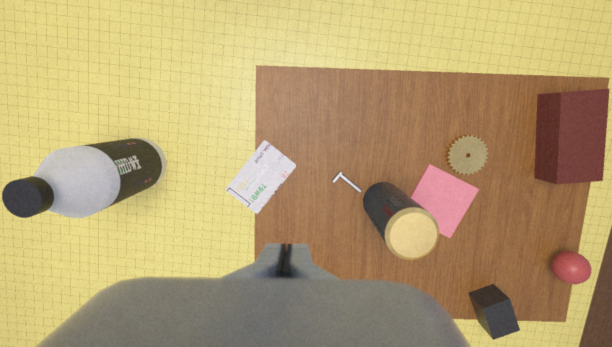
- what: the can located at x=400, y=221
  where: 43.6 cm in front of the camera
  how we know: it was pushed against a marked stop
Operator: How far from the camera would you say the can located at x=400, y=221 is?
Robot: The distance from the camera to the can located at x=400, y=221 is 43.6 cm.
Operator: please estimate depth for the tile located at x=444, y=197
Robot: The tile located at x=444, y=197 is at a depth of 61 cm.
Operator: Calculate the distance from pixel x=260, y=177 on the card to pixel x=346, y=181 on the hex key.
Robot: Going straight from pixel x=260, y=177 on the card to pixel x=346, y=181 on the hex key covers 15.3 cm.
